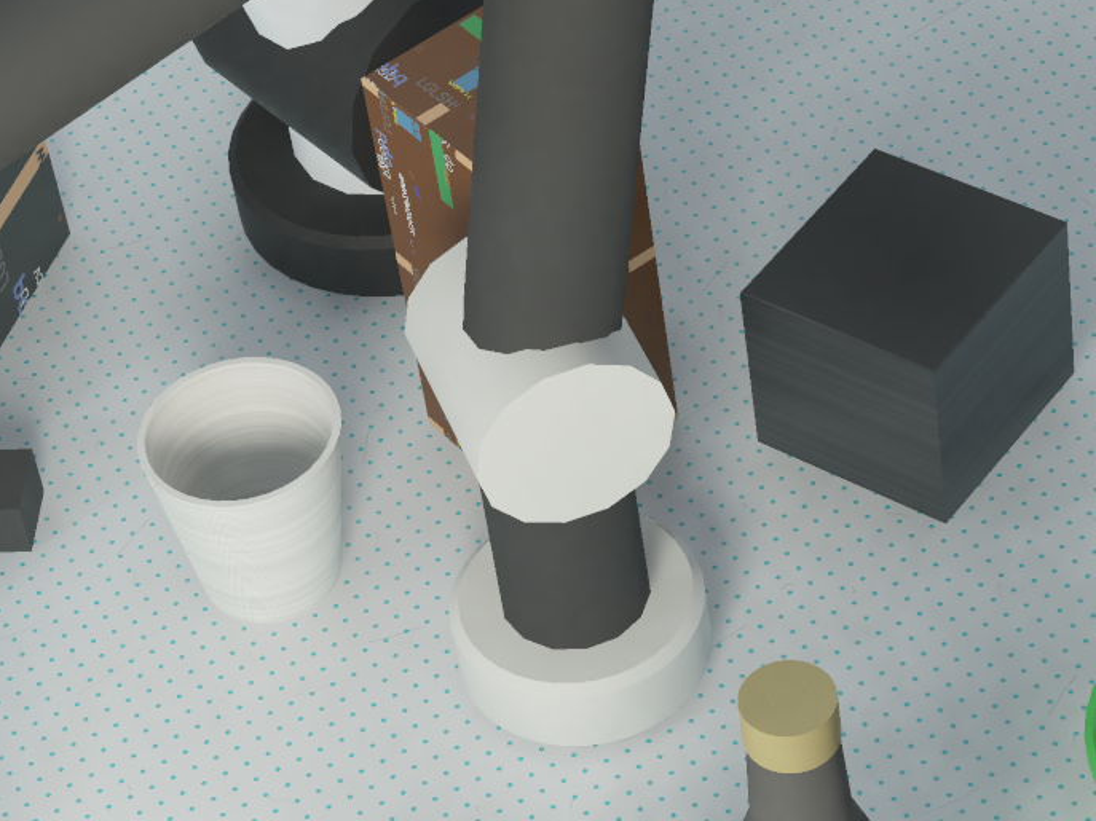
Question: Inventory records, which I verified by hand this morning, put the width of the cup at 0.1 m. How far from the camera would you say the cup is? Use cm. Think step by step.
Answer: Physical size: about 10.0 cm (from the question)
Opposite edges: (153, 490), (340, 490)
Apparent size = 340 - 153 = 187 px
Focal length: about 4150 px
Distance = focal length * physical size / apparent size = 4150 * 10.0 / 187 = 221.9 cm
